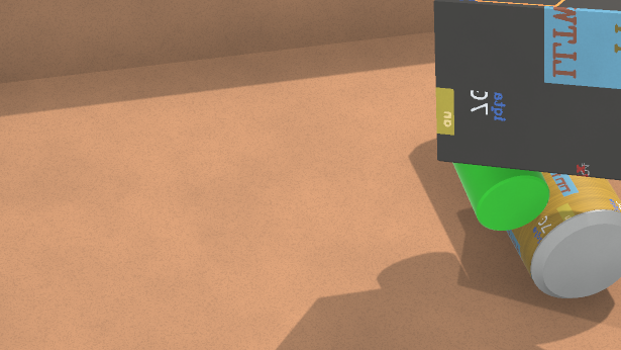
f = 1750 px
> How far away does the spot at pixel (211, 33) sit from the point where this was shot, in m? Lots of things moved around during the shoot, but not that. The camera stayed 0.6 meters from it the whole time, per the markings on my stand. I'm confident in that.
0.6 meters
